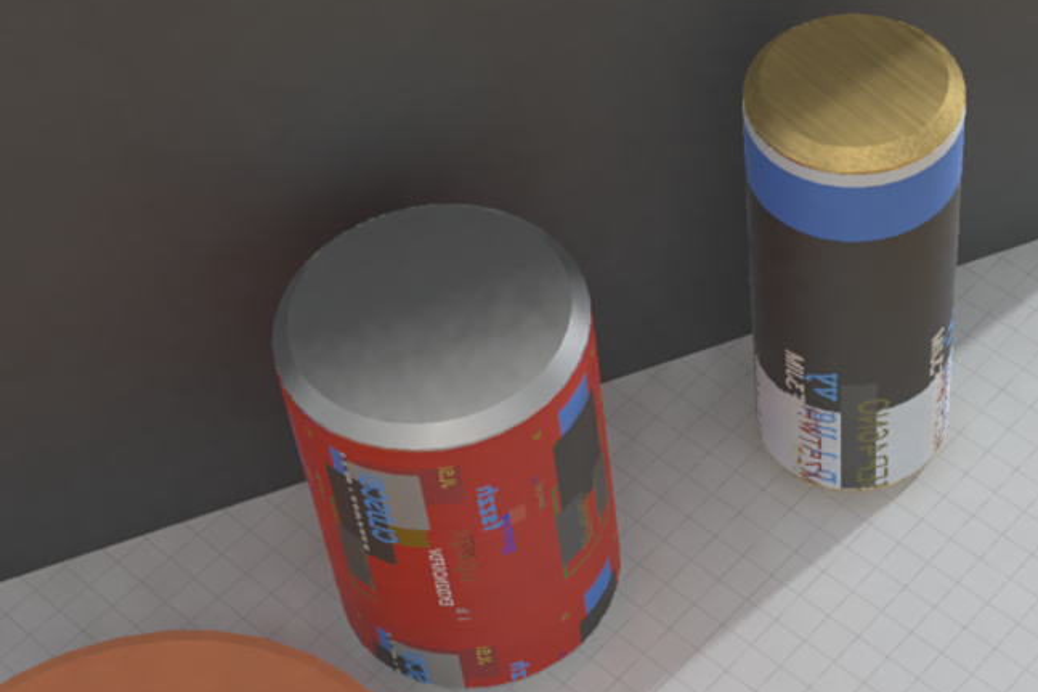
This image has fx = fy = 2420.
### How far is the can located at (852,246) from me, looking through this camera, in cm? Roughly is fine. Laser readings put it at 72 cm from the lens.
72

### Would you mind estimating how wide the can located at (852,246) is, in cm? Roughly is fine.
6

